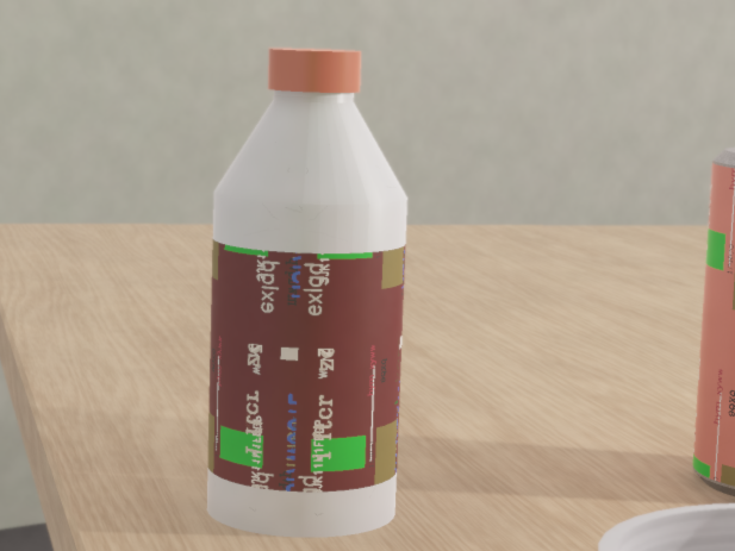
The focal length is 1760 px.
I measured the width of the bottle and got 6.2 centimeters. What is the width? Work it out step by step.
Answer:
True span ~ 6.2 cm (given)
There's nothing to calculate: the width is 6.2 cm.
